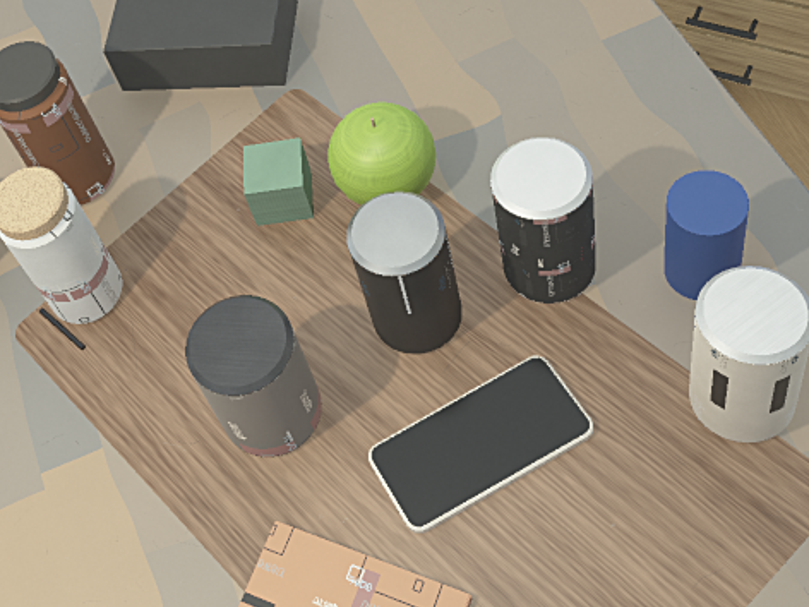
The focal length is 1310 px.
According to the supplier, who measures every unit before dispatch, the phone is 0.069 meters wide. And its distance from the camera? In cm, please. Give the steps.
Actual size = 6.9 cm (your figure)
Endpoints: (456, 400), (506, 486)
Size in pixels = sqrt((506 - 456)**2 + (486 - 400)**2) = 99 px
Depth = focal length * actual size / size in pixels = 1310 * 6.9 / 99 = 91.3 cm
